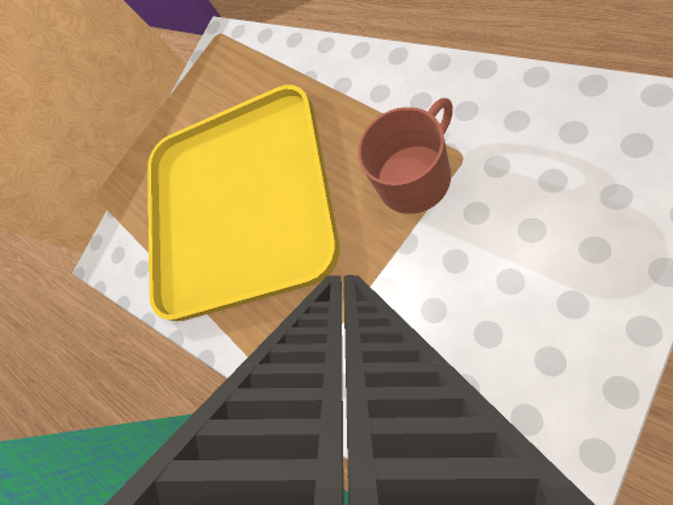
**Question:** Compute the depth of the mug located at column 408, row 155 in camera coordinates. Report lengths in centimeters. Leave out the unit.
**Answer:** 48.7

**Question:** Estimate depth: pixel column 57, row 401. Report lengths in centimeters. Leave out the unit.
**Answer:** 149.7

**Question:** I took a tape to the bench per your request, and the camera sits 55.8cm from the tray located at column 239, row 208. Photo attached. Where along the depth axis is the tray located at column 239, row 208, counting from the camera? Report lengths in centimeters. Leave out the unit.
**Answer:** 55.8

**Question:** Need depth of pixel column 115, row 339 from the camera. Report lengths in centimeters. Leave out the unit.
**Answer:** 148.1

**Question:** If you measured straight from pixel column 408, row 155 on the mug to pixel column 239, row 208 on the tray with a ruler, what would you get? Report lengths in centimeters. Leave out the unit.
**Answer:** 24.1

